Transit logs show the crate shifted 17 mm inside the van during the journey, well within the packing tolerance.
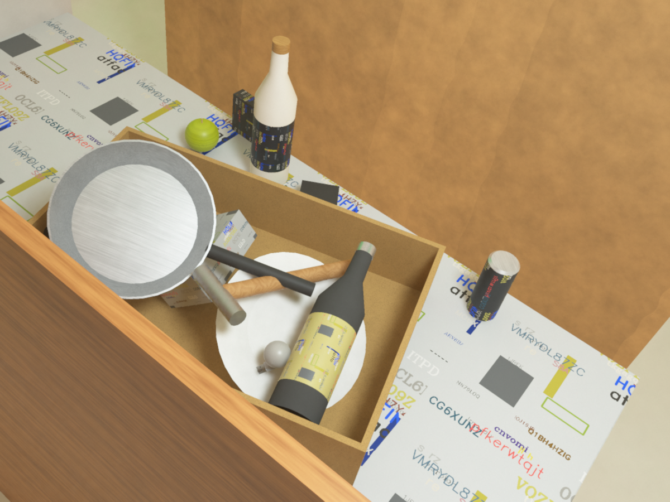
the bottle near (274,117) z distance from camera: 1236 mm
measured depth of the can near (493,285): 1141 mm
